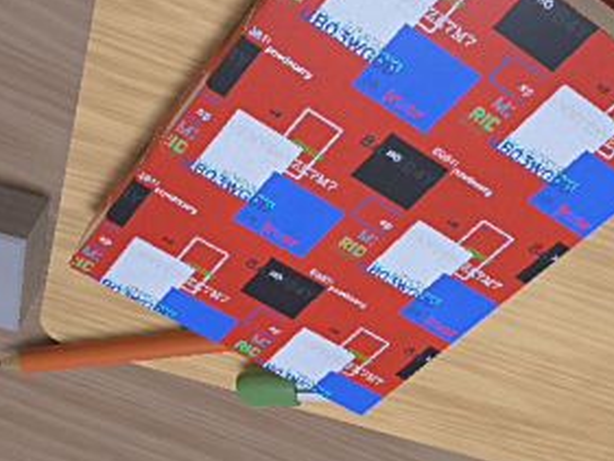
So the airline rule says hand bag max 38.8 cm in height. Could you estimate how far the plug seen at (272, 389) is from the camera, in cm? About 38.5 cm.
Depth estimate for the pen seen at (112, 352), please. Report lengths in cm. About 39 cm.
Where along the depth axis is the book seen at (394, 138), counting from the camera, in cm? About 27.2 cm.
